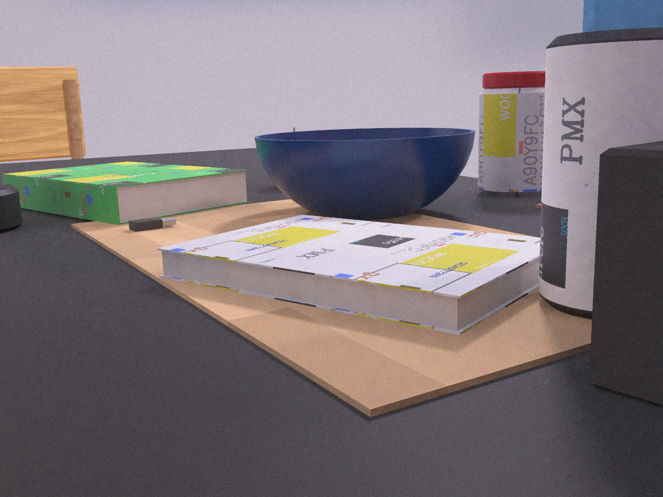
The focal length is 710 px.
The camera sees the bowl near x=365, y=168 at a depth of 524 mm.
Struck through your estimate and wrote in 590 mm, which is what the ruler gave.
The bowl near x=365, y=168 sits 590 mm from the camera.
